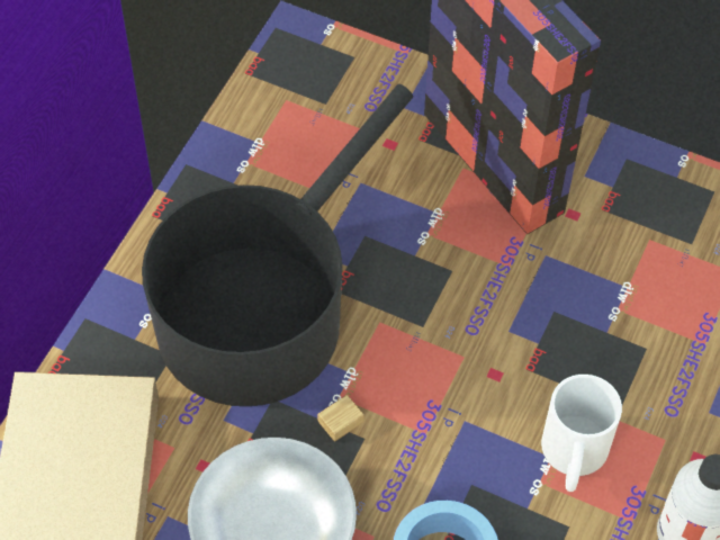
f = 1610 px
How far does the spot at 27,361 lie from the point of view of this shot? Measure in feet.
7.5 ft
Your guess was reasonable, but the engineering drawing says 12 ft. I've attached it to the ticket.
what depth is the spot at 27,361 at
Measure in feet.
12 ft
